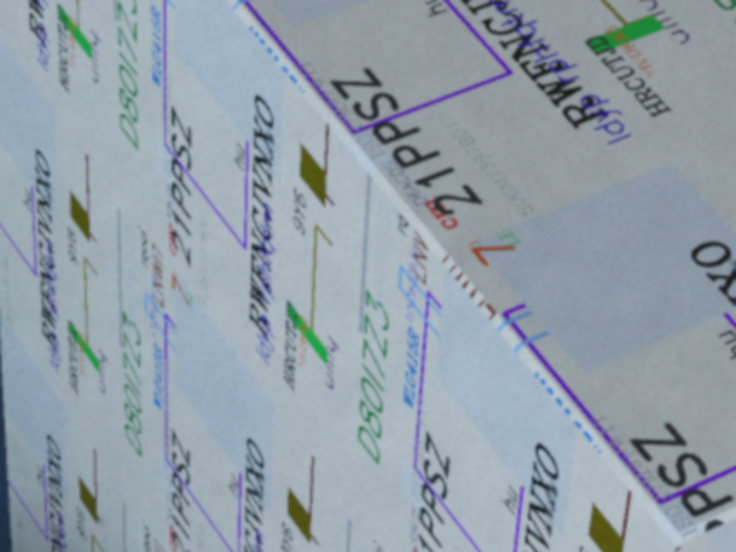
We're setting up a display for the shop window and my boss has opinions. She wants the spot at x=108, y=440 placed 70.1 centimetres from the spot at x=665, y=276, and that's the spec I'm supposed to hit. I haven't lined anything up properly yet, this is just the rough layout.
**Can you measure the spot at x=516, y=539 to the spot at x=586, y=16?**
6.5 centimetres.

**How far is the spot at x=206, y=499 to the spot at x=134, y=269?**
3.5 centimetres.

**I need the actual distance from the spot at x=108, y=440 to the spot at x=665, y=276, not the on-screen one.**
15.3 centimetres.

